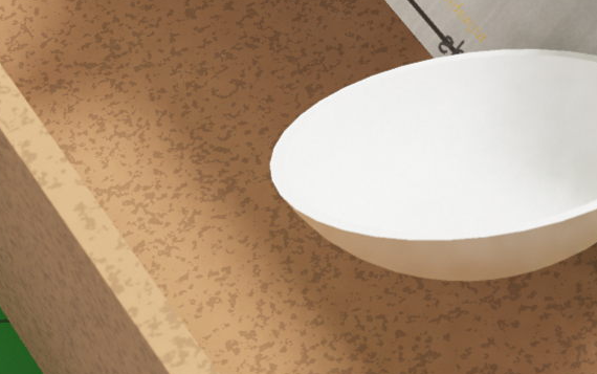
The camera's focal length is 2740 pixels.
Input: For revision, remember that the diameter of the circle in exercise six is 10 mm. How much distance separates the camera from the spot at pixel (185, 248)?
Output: 749 mm.
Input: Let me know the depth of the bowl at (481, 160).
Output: 650 mm.
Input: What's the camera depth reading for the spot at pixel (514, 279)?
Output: 723 mm.
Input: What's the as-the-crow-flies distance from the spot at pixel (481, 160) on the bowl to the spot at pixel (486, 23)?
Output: 41 mm.
